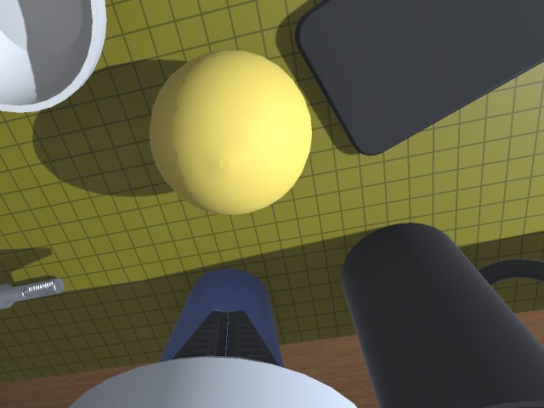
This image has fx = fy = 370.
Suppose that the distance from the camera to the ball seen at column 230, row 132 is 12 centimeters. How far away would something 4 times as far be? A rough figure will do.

48 centimeters

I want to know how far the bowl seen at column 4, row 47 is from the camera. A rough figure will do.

16 centimeters

